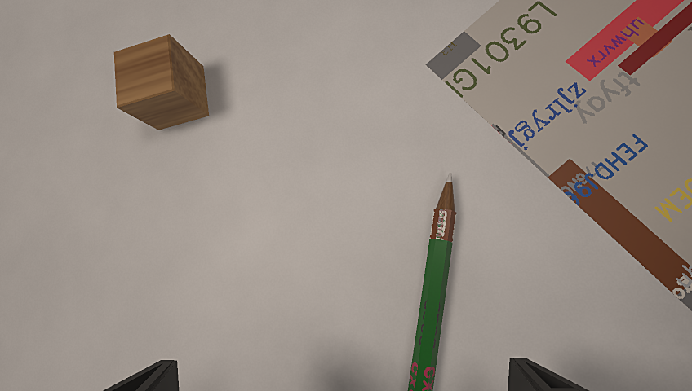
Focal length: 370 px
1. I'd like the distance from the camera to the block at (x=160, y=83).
16.6cm
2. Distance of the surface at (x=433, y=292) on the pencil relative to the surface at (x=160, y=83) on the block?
14.8cm
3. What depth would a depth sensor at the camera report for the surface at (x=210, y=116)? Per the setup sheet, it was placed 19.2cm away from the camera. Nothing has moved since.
19.2cm
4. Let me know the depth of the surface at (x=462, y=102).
16.8cm
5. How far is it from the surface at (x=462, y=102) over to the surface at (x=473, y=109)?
0.6cm
